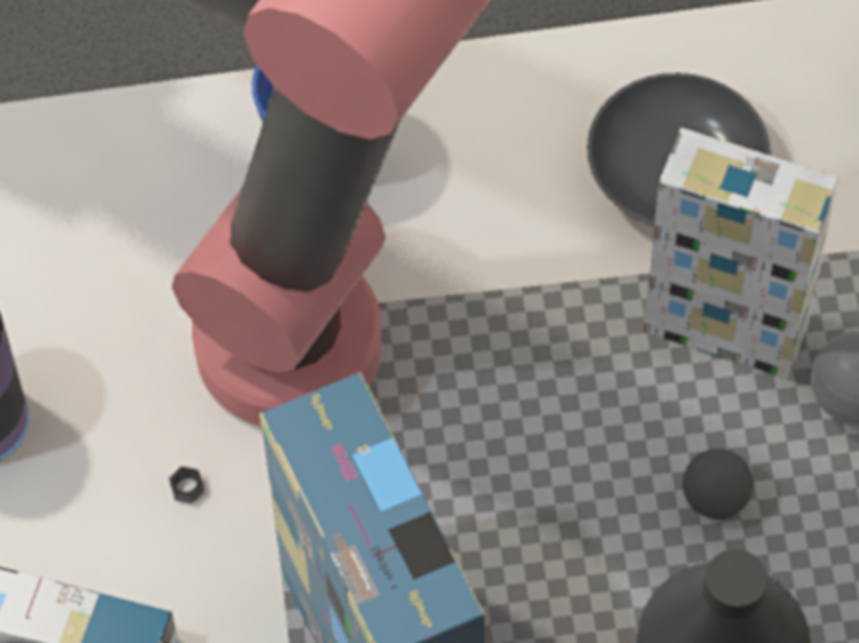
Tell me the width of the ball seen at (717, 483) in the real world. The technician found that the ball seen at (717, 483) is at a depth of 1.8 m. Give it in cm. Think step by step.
Depth: about 180.0 cm (given)
Edge pixels: (682, 483), (753, 483)
Span in pixels = 753 - 682 = 71 px
Focal length: about 2990 px
Real span = depth * span in pixels / focal length = 180.0 * 71 / 2990 = 4.3 cm
